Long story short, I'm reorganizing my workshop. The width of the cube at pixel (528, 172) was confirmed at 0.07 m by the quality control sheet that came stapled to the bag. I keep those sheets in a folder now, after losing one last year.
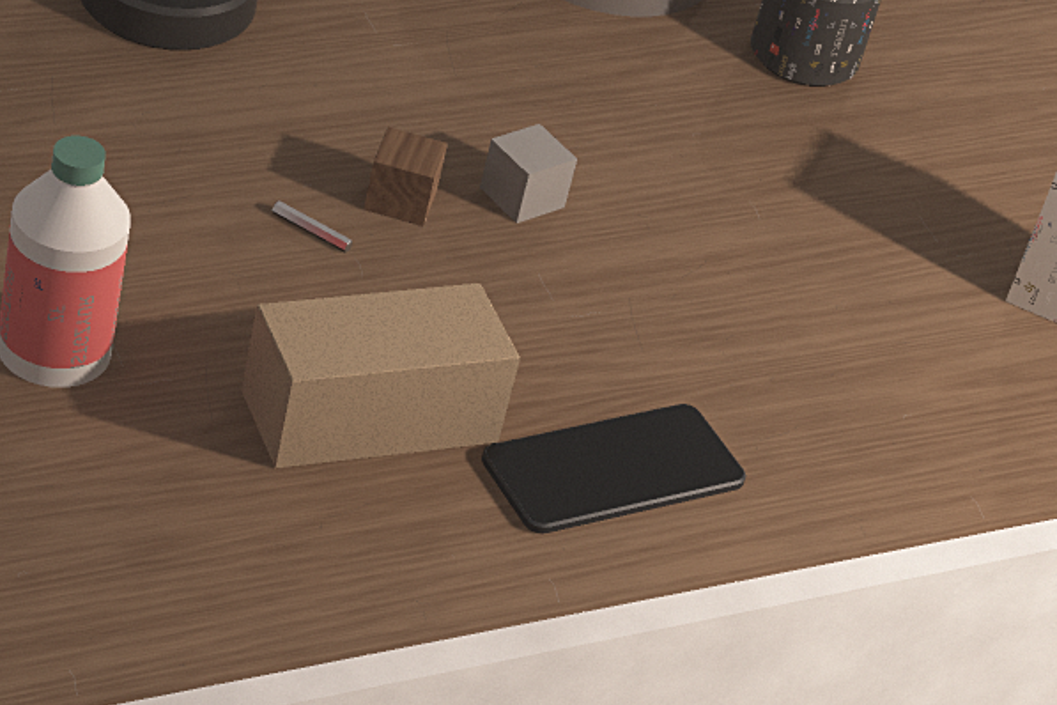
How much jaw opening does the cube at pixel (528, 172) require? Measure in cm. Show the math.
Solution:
True size = 7.0 cm (as stated)
Answer: 7.0 cm
